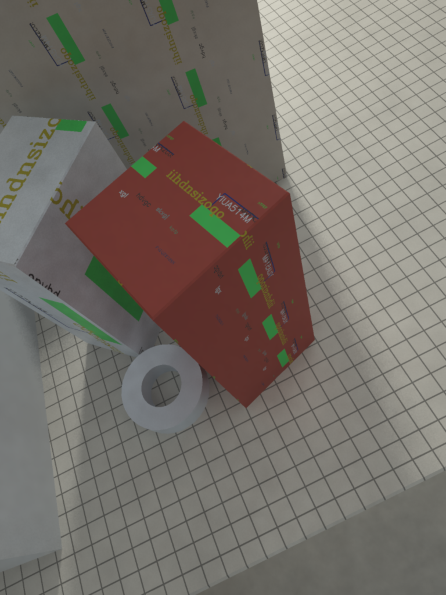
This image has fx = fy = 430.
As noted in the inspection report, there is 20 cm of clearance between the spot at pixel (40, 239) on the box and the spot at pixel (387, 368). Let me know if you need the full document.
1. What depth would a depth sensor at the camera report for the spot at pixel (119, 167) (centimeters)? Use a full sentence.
The camera is separated from the spot at pixel (119, 167) by 22.3 cm.
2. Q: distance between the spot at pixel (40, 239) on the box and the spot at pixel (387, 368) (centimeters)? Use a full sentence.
Taking depth into account, the spot at pixel (40, 239) on the box and the spot at pixel (387, 368) are 20 cm apart.
